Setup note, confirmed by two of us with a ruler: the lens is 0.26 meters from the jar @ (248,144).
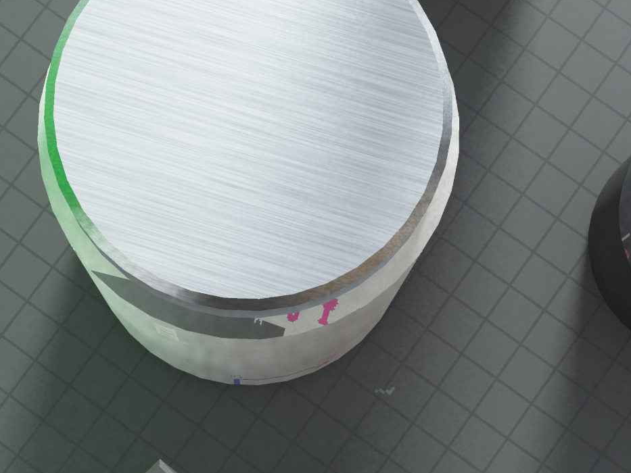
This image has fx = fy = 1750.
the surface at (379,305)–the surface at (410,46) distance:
0.05 meters
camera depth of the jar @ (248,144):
0.26 meters
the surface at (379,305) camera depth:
0.3 meters
